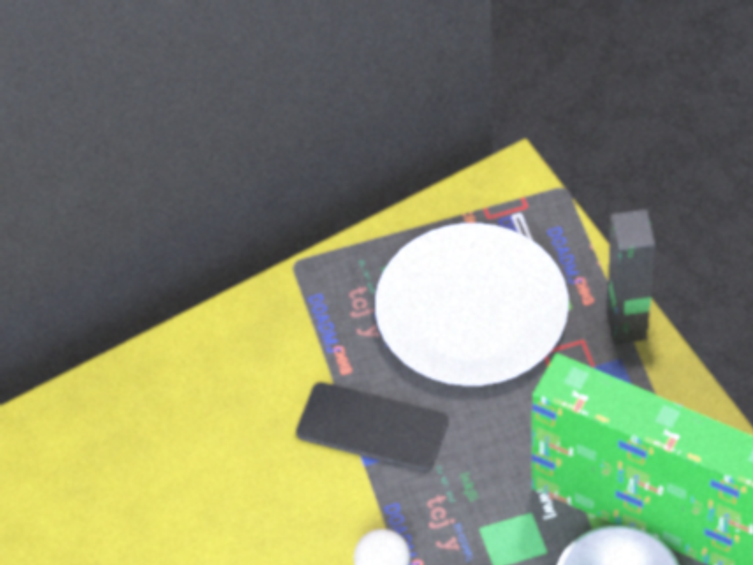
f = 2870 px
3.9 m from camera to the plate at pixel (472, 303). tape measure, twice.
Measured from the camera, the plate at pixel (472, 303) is 3.9 m away.
